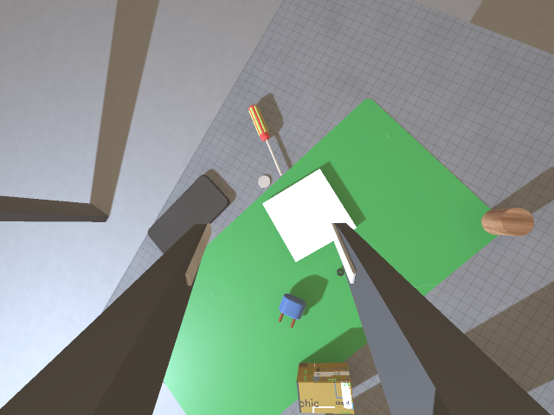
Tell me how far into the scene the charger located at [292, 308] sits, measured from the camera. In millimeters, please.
348 mm
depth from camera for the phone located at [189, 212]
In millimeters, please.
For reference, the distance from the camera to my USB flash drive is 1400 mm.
402 mm
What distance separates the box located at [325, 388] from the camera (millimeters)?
314 mm
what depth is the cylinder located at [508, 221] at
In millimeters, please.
298 mm
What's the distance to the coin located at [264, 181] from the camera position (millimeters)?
390 mm
